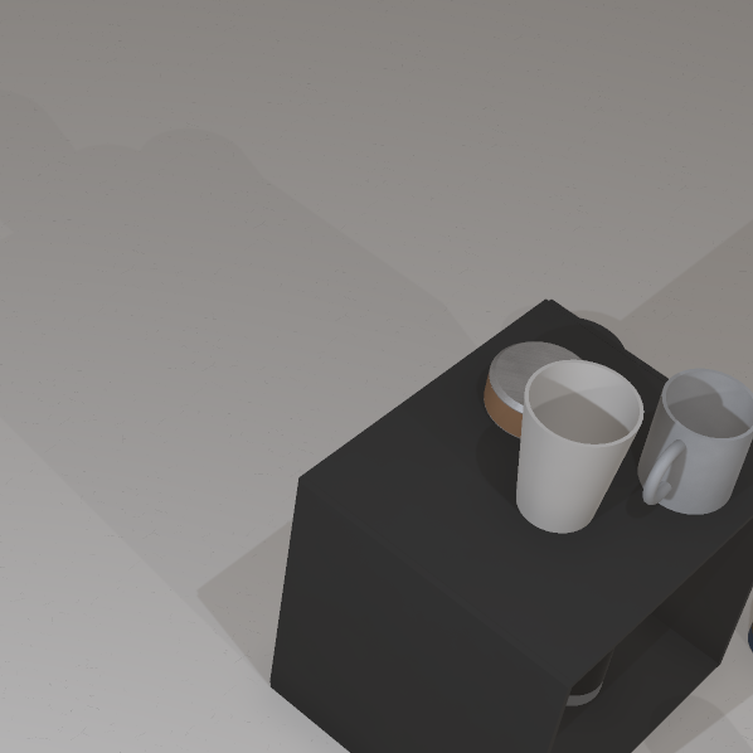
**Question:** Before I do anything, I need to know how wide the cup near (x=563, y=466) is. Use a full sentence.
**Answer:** Width-wise, the cup near (x=563, y=466) comes in at 0.08 metres.

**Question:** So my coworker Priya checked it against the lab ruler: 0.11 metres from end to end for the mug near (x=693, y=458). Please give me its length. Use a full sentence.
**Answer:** The overall length of the mug near (x=693, y=458) works out to 0.11 metres.

